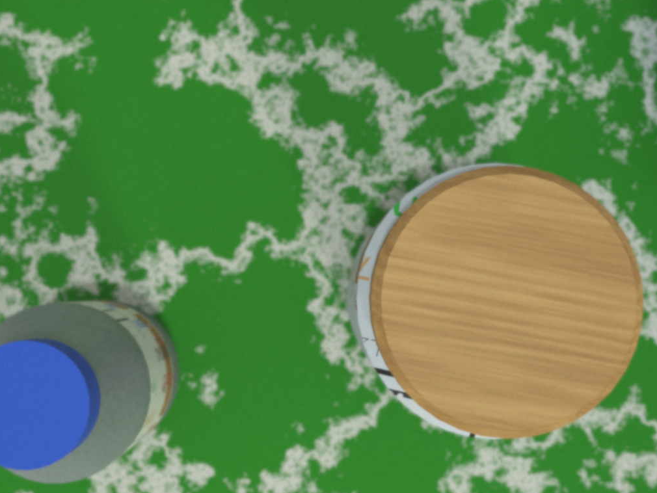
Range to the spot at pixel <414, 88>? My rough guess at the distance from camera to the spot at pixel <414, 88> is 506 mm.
Roughly 369 mm

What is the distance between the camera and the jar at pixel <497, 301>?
Roughly 238 mm

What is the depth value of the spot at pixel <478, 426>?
Roughly 237 mm

